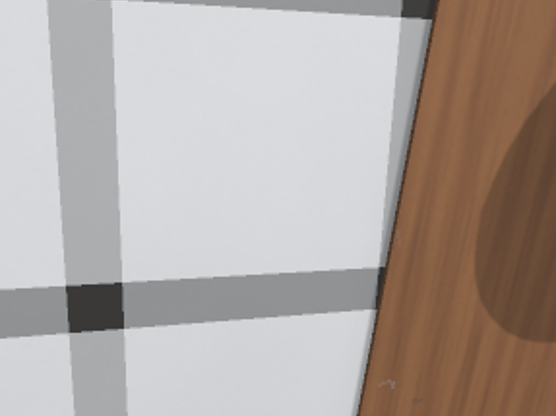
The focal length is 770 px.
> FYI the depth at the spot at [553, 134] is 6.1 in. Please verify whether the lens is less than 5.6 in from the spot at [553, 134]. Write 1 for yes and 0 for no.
0
